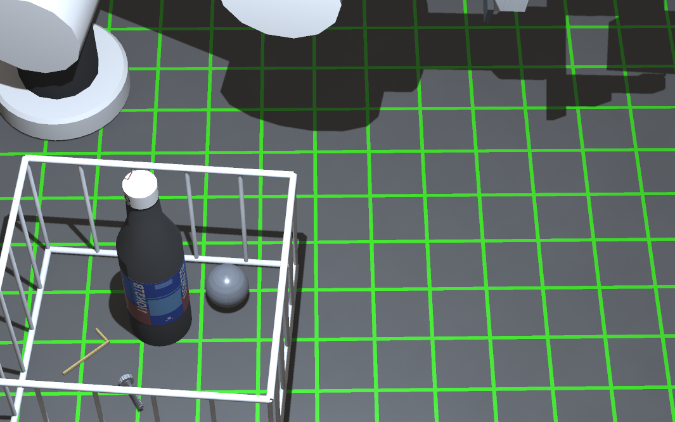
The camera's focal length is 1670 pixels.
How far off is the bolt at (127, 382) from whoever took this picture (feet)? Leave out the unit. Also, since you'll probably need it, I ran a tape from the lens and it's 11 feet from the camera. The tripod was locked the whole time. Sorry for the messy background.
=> 11
